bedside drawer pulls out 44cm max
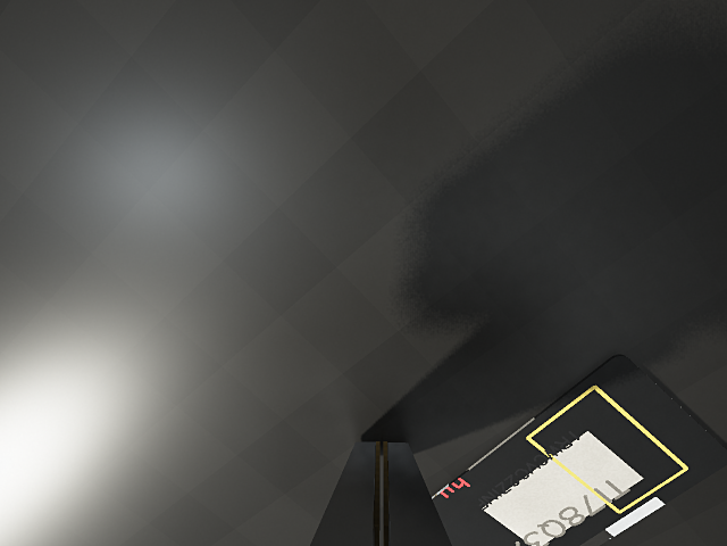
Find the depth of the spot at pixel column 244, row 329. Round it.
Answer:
12cm
